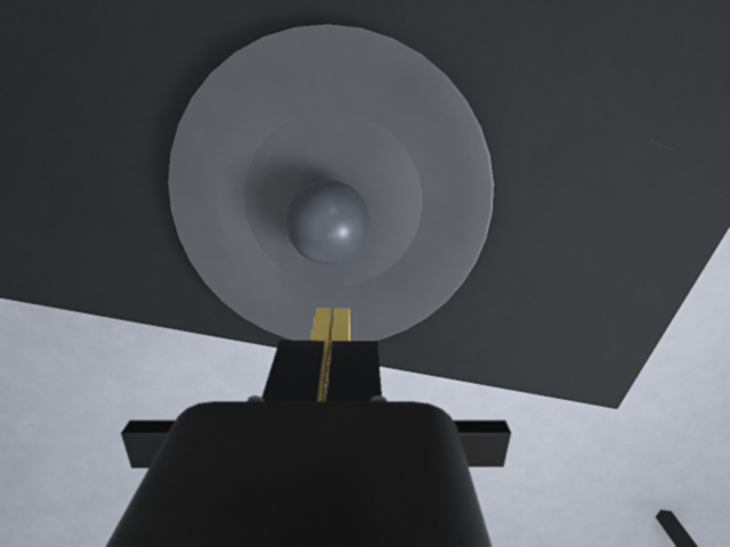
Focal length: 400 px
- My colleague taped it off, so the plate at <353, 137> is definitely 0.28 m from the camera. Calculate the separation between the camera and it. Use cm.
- Seen from the camera, the plate at <353, 137> lies at a depth of 28 cm.
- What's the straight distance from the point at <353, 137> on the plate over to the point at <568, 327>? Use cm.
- A straight line from the point at <353, 137> on the plate to the point at <568, 327> would be 24.2 cm long.
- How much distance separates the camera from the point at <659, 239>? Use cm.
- The scene depth at the point at <659, 239> is 31.7 cm.
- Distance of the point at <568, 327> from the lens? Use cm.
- The range from the camera to the point at <568, 327> is 34.9 cm.
